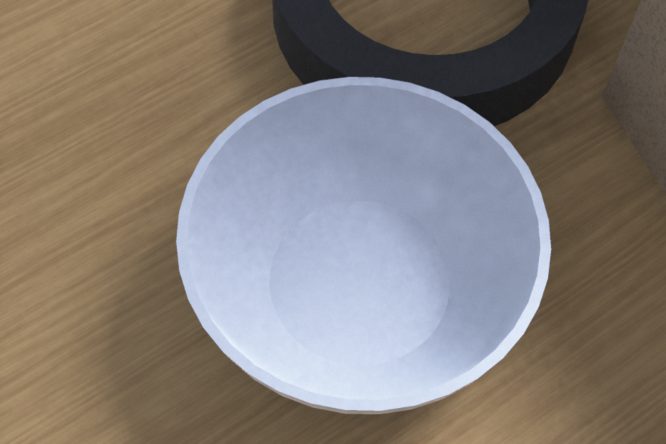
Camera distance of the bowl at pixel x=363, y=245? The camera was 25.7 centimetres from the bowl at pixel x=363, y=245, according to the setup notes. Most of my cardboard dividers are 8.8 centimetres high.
25.7 centimetres

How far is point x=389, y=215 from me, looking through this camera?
26.1 centimetres

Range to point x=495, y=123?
27.5 centimetres

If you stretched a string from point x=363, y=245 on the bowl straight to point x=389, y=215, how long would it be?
1 centimetre

